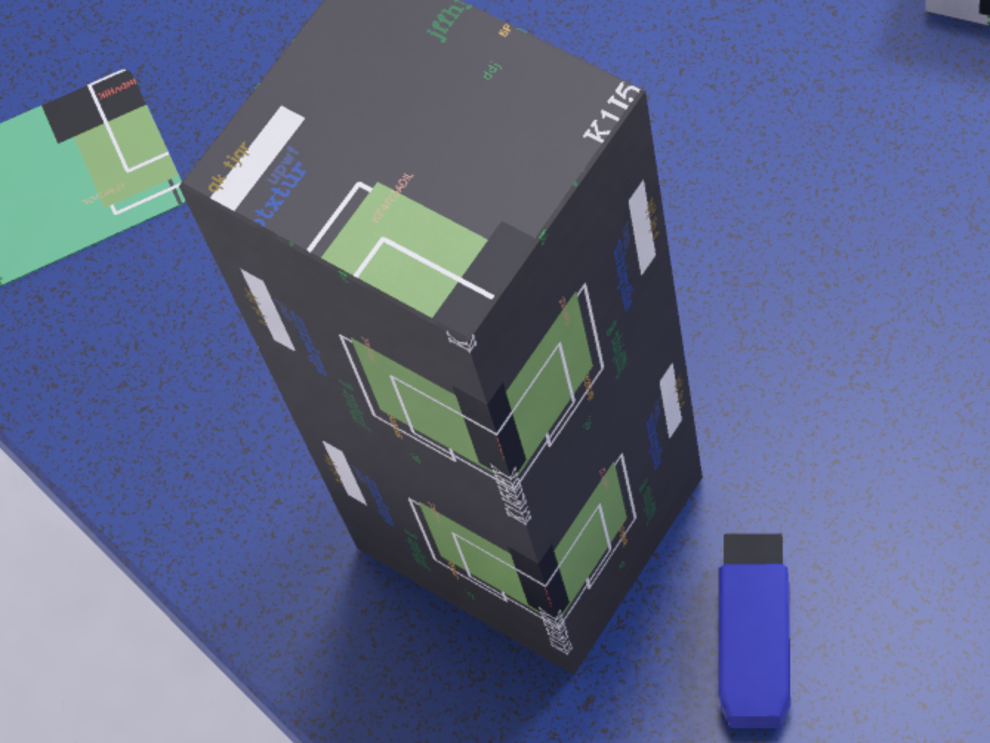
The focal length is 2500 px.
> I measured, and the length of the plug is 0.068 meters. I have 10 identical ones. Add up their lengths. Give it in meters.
0.68 meters
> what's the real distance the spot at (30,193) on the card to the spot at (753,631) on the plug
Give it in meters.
about 0.342 meters
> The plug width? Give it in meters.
about 0.024 meters
